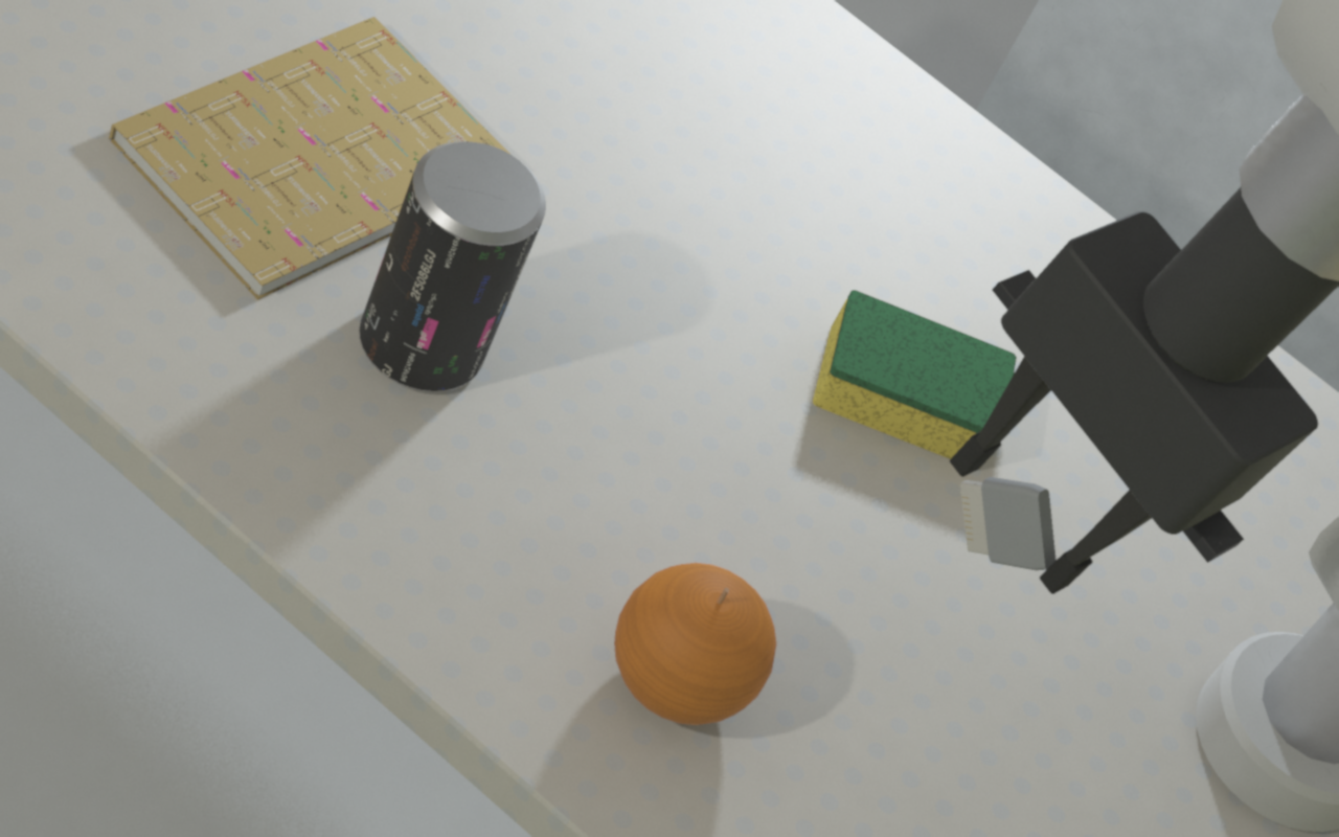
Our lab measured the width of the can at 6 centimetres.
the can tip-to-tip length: 12 centimetres.
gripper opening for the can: 6 centimetres.
